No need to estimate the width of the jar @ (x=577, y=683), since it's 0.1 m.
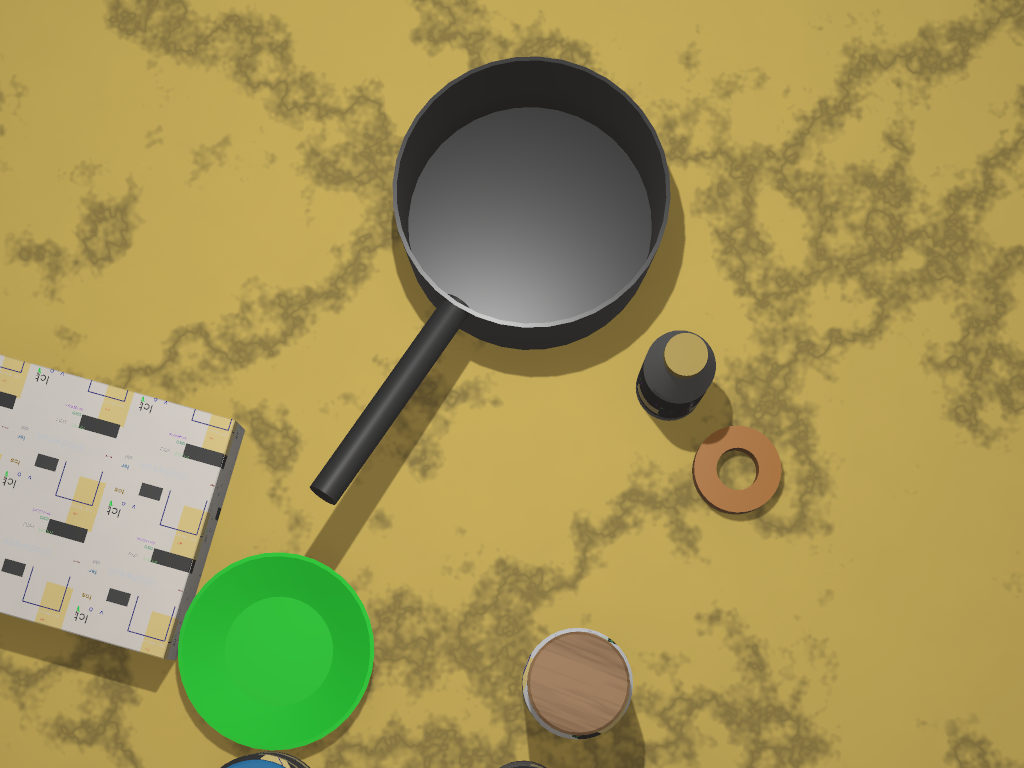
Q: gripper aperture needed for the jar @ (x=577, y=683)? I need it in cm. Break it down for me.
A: Physical span = 10.0 cm (from the question)
Answer: 10.0 cm
